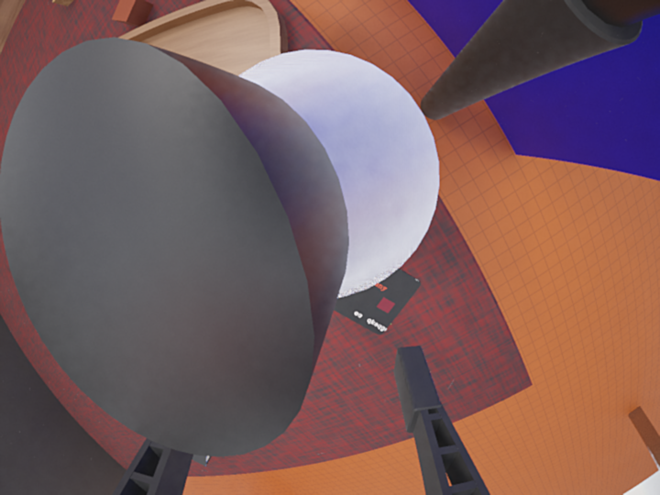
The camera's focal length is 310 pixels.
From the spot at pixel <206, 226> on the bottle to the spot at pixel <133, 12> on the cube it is 27.7cm.
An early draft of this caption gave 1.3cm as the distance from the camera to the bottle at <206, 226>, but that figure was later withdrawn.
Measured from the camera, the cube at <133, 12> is 15.5cm away.
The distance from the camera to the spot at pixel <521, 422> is 121cm.
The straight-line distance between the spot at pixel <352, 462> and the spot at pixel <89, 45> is 195.6cm.
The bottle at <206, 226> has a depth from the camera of 1.2cm.
